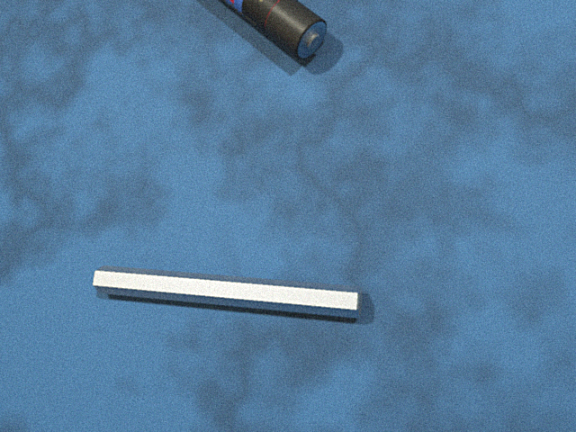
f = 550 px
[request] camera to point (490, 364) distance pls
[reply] Point (490, 364) sits about 15.1 centimetres away.
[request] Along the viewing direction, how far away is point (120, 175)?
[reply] Roughly 19.1 centimetres from the viewpoint.
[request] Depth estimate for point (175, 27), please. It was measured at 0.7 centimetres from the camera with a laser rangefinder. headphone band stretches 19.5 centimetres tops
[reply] Roughly 19.9 centimetres. The 0.7 centimetres figure must have the wrong number or unit.
